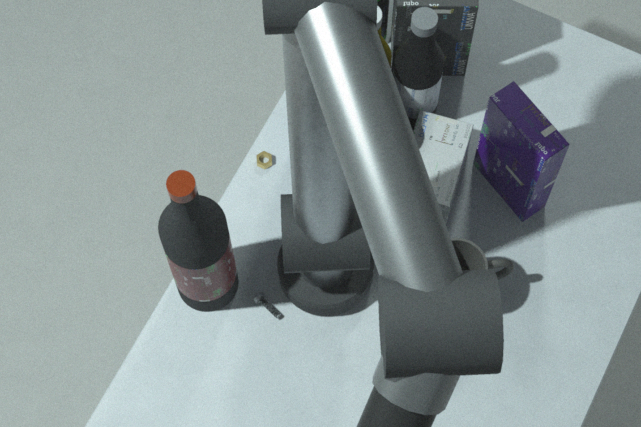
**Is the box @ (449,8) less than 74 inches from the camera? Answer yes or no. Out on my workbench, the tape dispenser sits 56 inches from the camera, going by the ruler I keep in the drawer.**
yes

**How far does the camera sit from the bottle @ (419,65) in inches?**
58.5 inches

